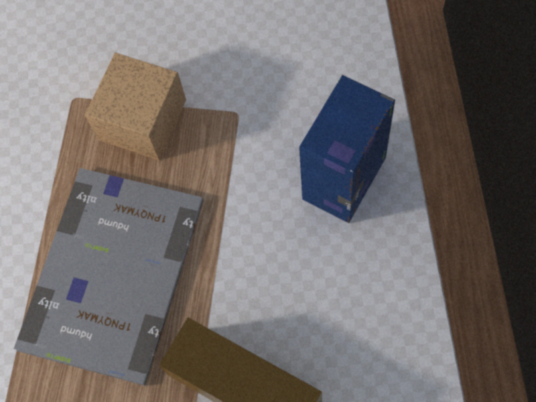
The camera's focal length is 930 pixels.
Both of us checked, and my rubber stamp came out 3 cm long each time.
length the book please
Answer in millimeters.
231
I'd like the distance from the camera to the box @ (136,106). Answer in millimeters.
1096
